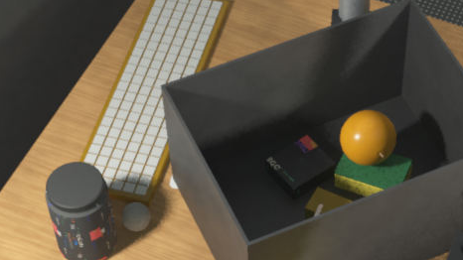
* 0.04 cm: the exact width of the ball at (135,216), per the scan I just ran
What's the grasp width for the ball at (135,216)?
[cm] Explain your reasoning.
0.04 cm can't be right, so I'll go by the picture.
Distance from the camera ≈ 195.1 cm
Edge pixels: (121, 216), (149, 216)
Span in the image = 149 − 121 = 28 px
Focal length ≈ 1320 px
True span = distance from the camera × span in the image / focal length = 195.1 × 28 / 1320 = 4.1 cm
